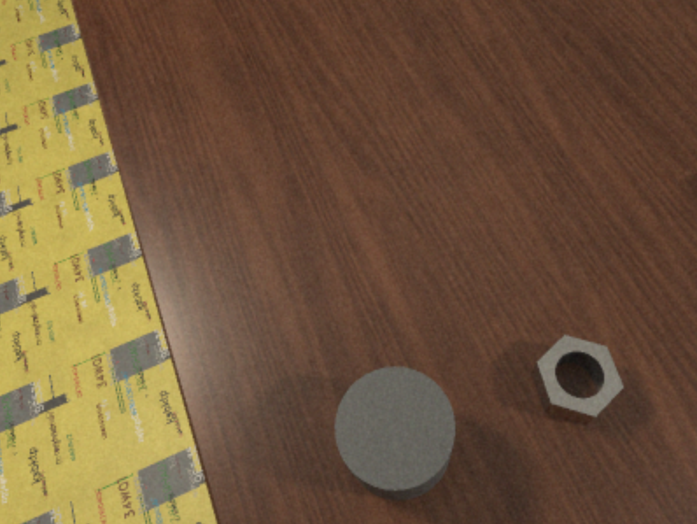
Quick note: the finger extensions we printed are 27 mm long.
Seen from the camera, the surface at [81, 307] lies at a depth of 1058 mm.
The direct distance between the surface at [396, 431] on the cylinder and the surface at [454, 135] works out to 182 mm.
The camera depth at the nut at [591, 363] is 261 mm.
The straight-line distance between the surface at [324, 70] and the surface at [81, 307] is 843 mm.
